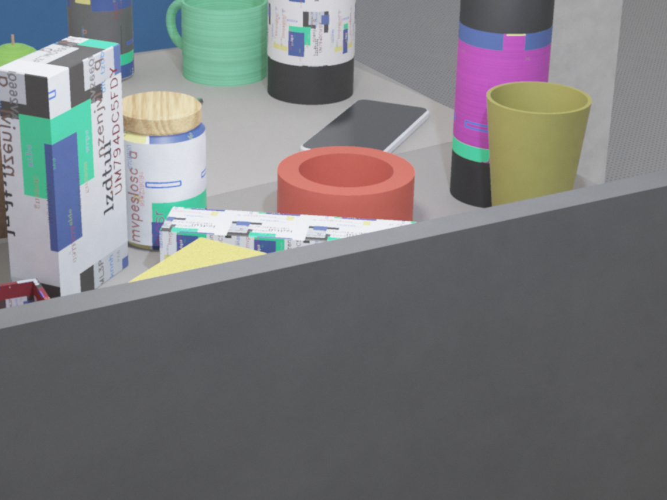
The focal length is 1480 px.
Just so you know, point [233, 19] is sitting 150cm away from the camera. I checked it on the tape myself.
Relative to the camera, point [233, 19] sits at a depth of 150cm.
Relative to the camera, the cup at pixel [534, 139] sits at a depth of 112.8cm.
